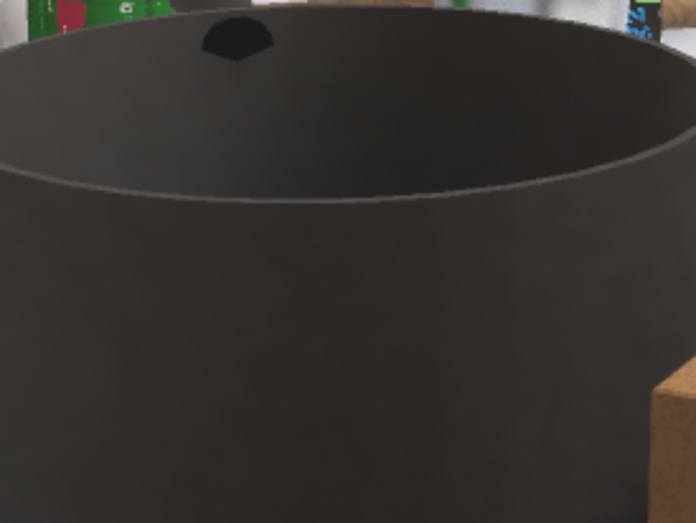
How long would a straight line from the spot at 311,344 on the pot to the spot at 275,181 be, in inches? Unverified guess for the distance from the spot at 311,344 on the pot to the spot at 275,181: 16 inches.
7.6 inches or so.
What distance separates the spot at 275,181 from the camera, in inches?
28.8 inches, roughly.
